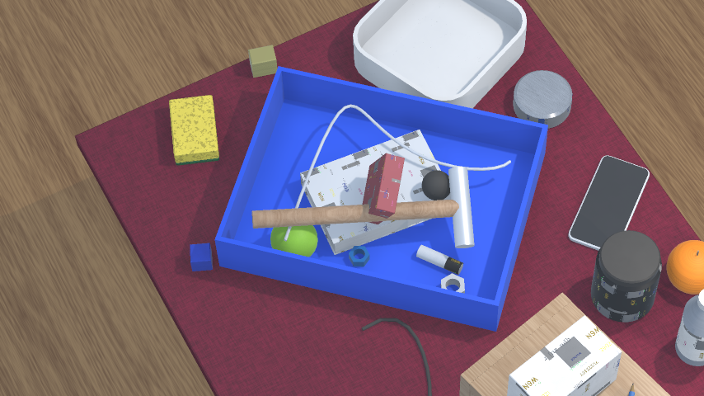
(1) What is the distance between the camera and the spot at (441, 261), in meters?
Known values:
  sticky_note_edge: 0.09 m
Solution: ~2.65 m
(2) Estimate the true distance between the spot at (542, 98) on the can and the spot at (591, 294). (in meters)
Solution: ~0.32 m
